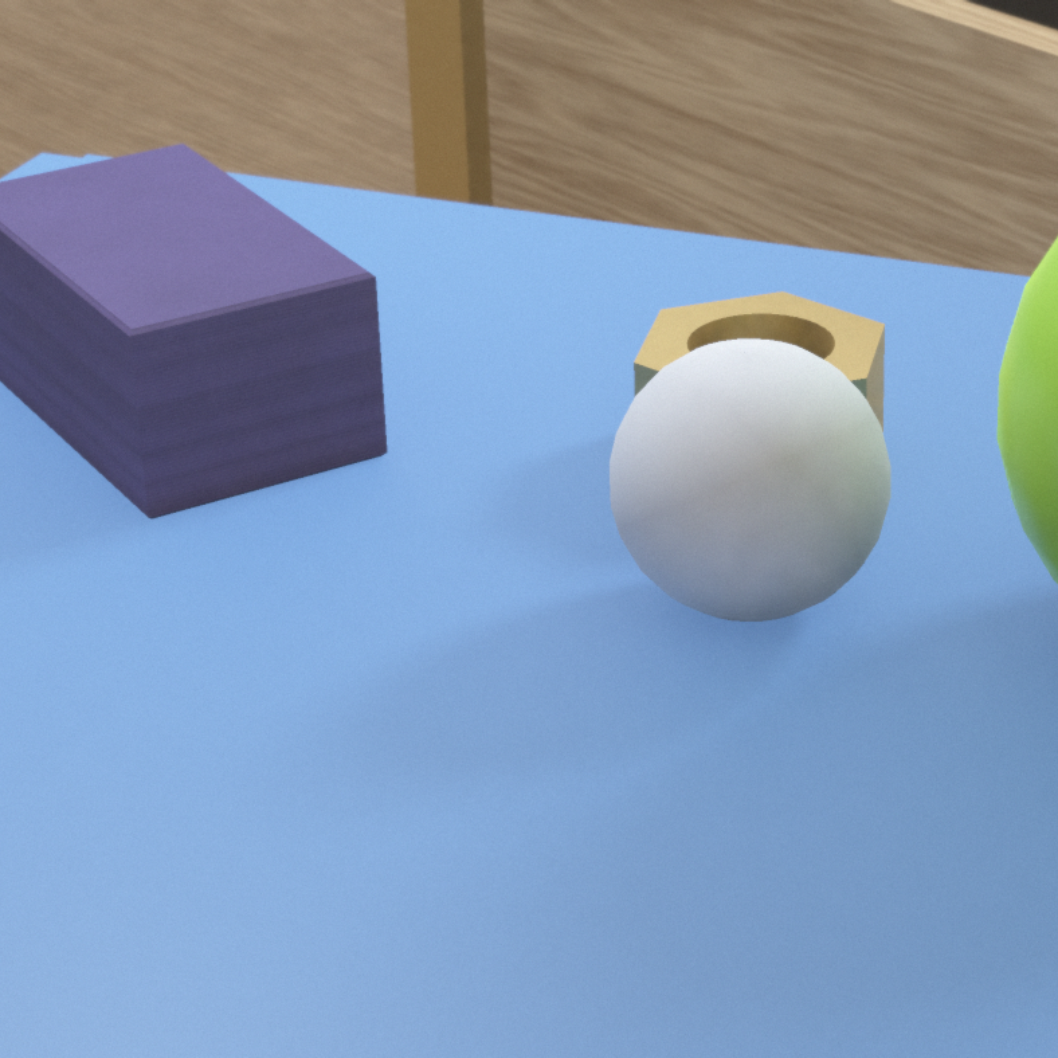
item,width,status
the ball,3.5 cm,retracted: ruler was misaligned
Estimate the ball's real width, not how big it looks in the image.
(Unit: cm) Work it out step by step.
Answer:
Distance ≈ 46.1 cm
Endpoints: (610, 479), (890, 479)
Apparent size = 890 - 610 = 280 px
Focal length ≈ 3120 px
True size = distance × apparent size / focal length = 46.1 × 280 / 3120 = 4.1 cm
